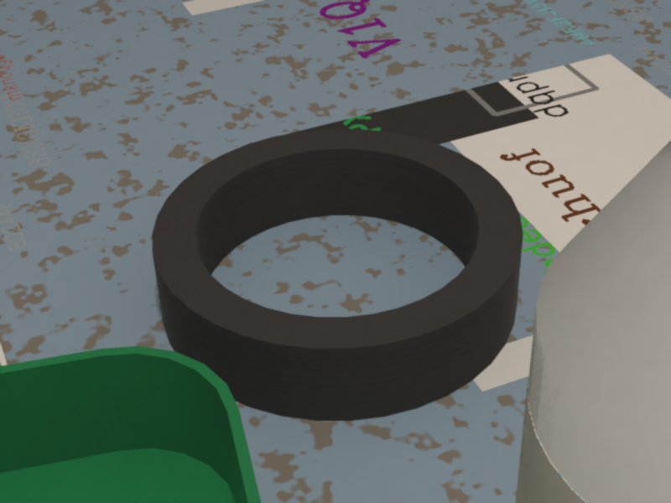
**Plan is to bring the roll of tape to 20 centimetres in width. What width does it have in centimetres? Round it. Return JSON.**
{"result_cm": 9}

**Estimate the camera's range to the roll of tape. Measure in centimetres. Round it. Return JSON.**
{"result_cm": 27}

